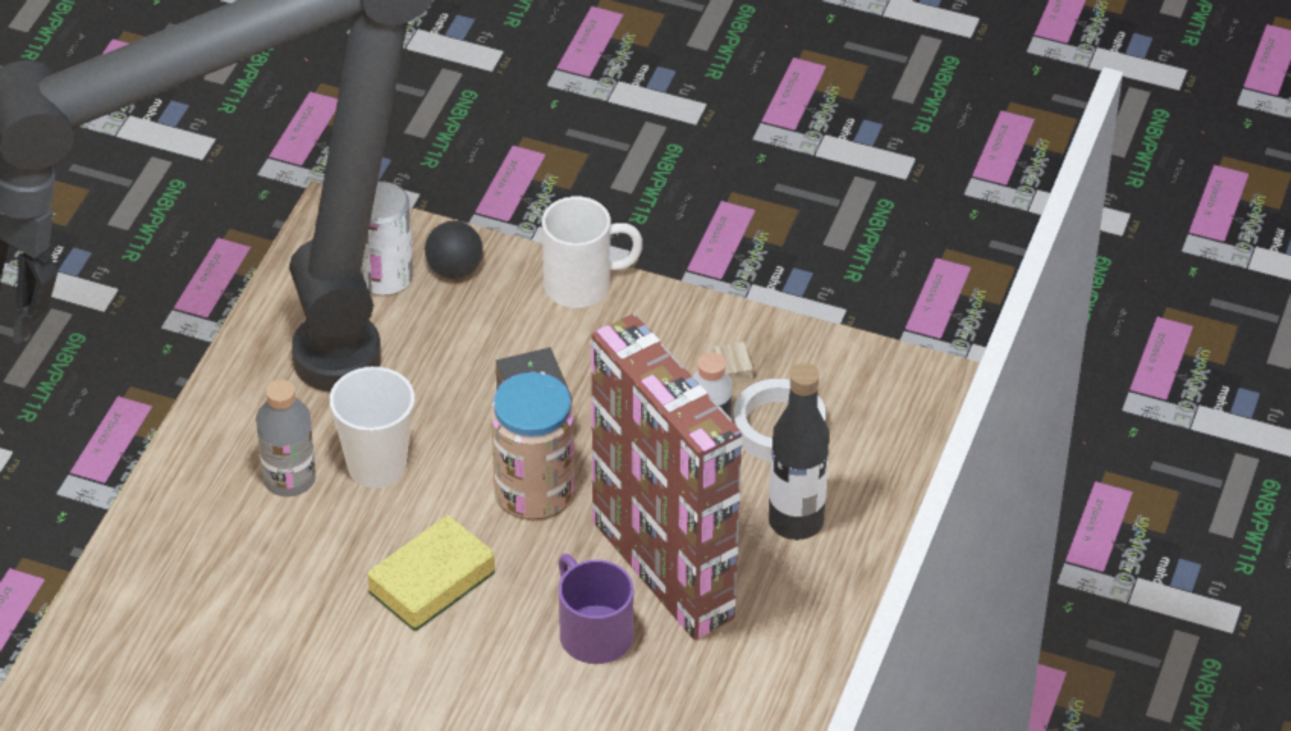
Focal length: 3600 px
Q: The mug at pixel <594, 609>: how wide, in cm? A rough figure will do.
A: Something like 7 centimetres.
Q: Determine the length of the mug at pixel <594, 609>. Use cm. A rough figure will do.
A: 11 centimetres, roughly.
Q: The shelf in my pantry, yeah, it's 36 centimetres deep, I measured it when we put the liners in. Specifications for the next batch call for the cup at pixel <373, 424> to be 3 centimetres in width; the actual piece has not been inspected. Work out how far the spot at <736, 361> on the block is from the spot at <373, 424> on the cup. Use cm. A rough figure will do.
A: Straight line: 41 centimetres.
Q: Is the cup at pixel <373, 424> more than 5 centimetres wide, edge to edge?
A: yes
